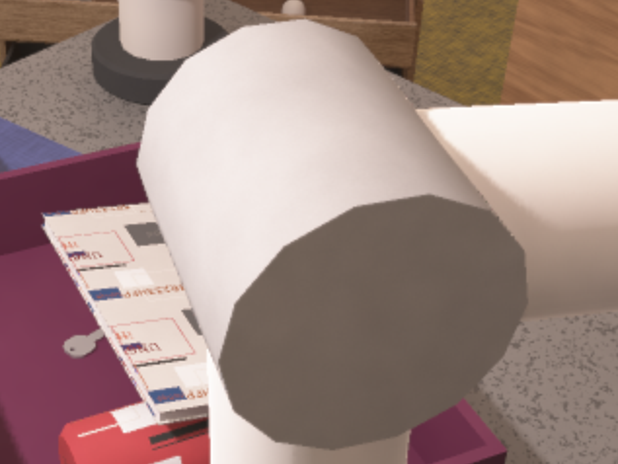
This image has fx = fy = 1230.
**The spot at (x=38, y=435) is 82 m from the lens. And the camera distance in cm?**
It looks closer to 82cm, so I'd double-check that 82 m.

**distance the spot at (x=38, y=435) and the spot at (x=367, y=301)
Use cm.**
About 52cm

